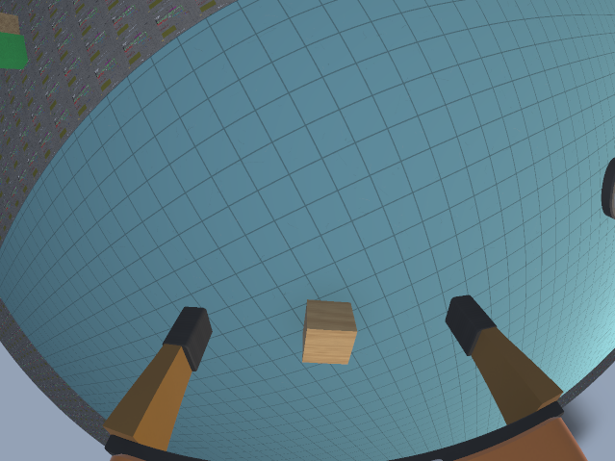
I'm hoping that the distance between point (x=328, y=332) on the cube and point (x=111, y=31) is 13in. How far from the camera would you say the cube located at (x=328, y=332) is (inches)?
The depth of the cube located at (x=328, y=332) is 8.4in.

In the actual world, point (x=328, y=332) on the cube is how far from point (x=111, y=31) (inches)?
The segment joining point (x=328, y=332) on the cube and point (x=111, y=31) has a length of 56.3in.

